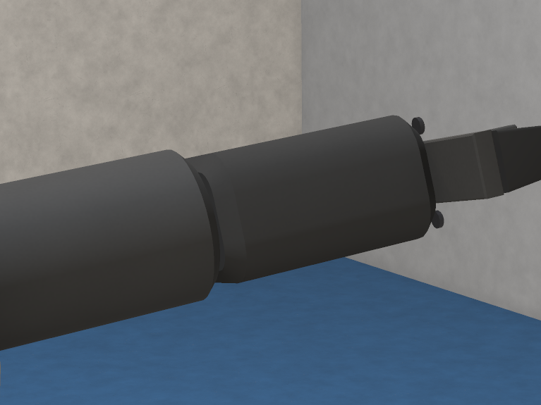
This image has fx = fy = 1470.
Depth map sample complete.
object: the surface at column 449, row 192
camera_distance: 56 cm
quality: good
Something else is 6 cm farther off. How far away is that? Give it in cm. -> It works out to 62 cm.
